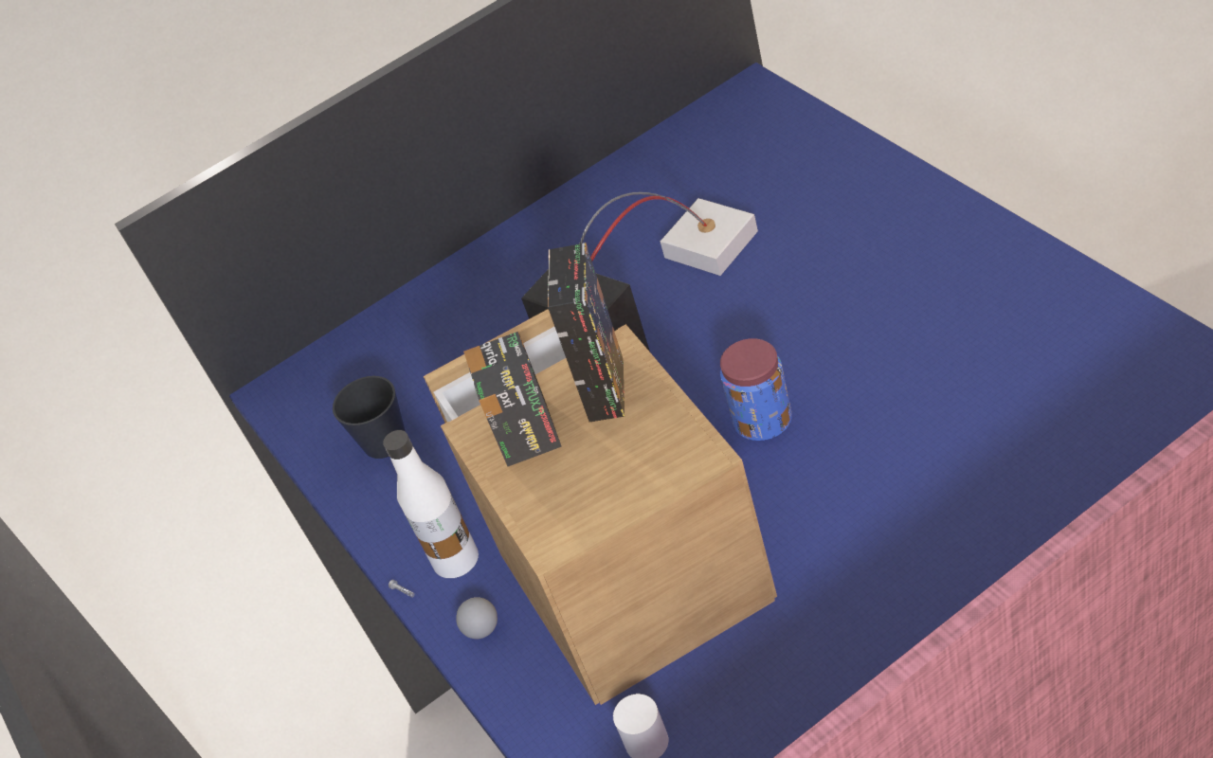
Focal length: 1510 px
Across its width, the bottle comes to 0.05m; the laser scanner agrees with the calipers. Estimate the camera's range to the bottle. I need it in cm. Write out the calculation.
Actual span ≈ 5.0 cm (from the question)
Edge pixels: (405, 514), (449, 492)
Apparent span = √((449 - 405)² + (514 - 492)²) = 49 px
Depth = focal length × actual span / apparent span = 1510 × 5.0 / 49 = 154.1 cm
